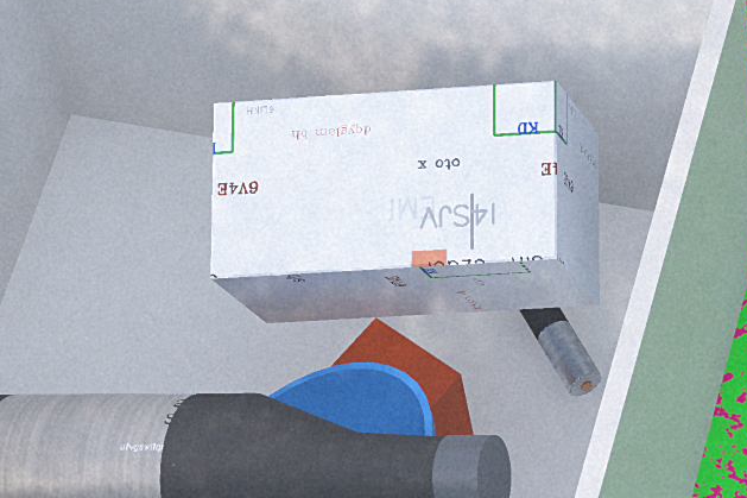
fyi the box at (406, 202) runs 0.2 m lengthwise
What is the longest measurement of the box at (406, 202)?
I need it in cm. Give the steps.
Real size = 20.0 cm (as stated)
No estimate is needed, so the answer is 20.0 cm.
